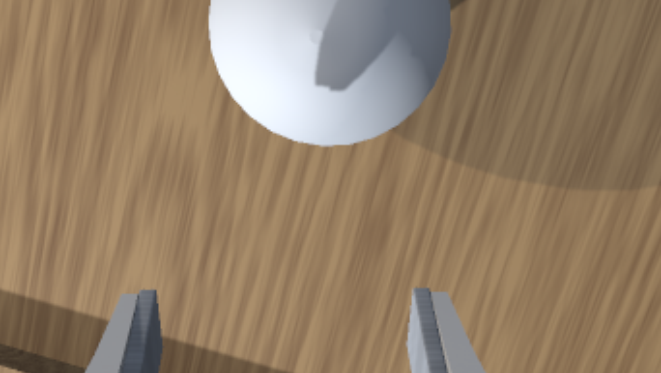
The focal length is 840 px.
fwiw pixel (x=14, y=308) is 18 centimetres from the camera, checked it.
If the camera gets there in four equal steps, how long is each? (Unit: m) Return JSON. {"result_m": 0.045}
